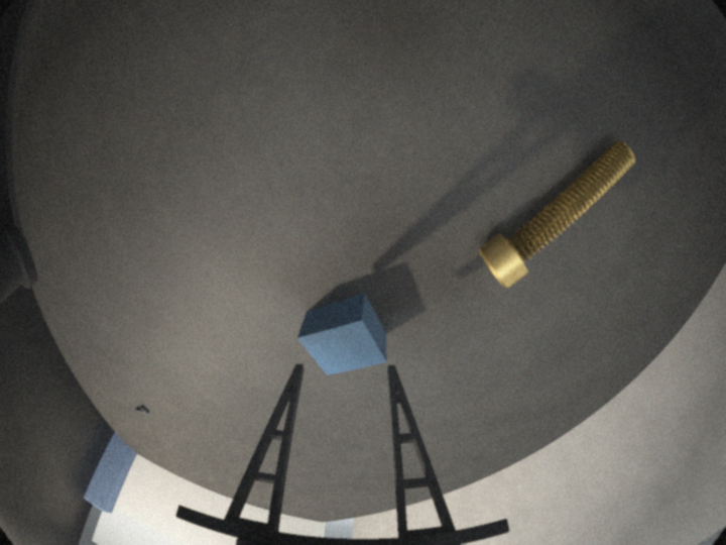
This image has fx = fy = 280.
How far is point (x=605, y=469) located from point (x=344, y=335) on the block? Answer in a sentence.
The Euclidean distance from point (x=344, y=335) on the block to point (x=605, y=469) measures 52.4 cm.

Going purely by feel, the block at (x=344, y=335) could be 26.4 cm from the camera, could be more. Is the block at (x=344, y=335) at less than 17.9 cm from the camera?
Yep.

